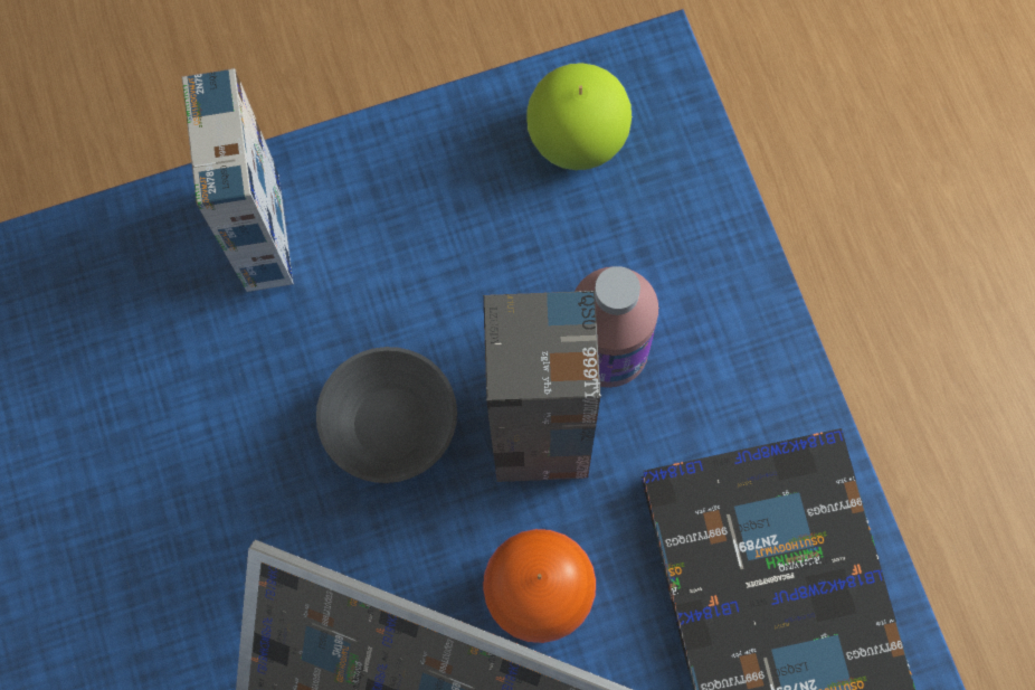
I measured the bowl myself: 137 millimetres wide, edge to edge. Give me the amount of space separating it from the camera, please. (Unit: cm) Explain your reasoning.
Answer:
True span ≈ 13.7 cm (given)
Edge pixels: (324, 445), (448, 383)
Apparent span = sqrt((448 - 324)^2 + (445 - 383)^2) = 139 px
Focal length ≈ 1410 px
Depth = focal length * true span / apparent span = 1410 * 13.7 / 139 = 139.0 cm
